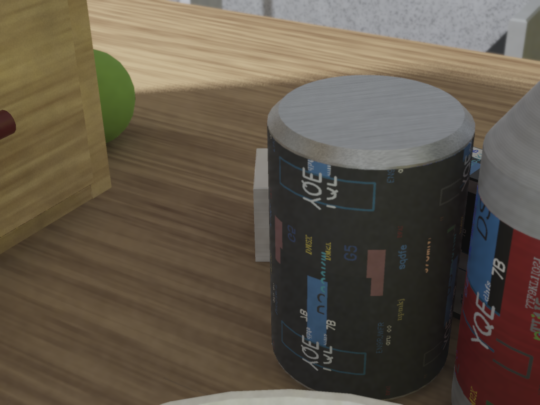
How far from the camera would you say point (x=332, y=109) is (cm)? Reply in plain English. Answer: It's about 28.9 cm away.
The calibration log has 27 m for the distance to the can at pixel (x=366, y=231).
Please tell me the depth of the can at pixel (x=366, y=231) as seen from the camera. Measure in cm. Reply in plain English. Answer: I think there's been a mix-up: it looks like 27.2 cm, not 27 m.
